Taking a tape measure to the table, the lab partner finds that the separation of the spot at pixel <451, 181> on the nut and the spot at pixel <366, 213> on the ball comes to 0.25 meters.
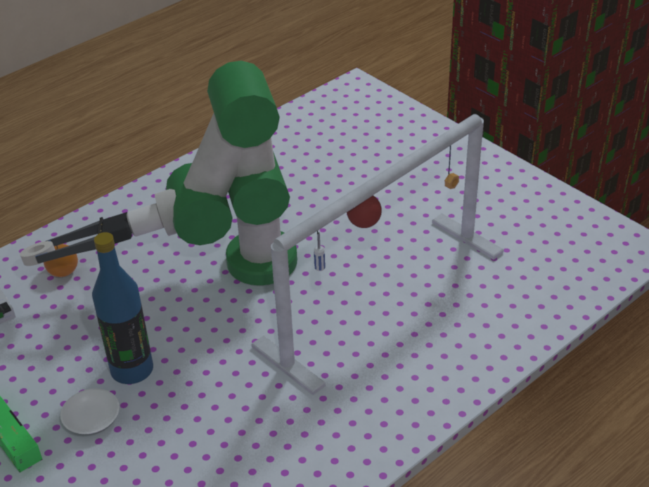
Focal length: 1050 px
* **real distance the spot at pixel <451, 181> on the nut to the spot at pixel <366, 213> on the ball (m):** 0.25
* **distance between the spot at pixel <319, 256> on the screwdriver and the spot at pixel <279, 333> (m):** 0.16
